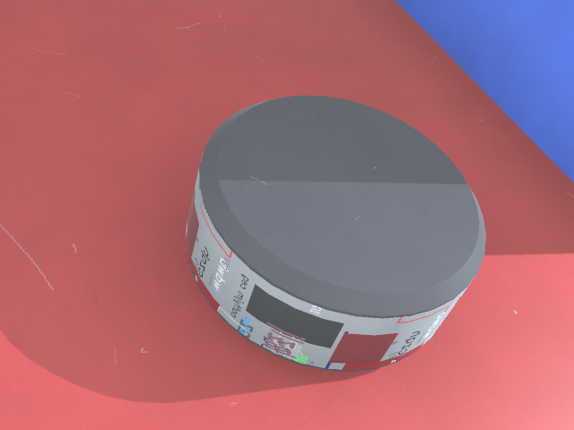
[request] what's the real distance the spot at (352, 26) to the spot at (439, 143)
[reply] 3.2 in.
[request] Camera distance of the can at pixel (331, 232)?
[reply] 7.2 in.
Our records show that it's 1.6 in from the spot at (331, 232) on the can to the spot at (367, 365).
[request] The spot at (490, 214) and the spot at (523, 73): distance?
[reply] 3 in.
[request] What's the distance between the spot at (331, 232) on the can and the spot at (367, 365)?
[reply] 1.6 in.
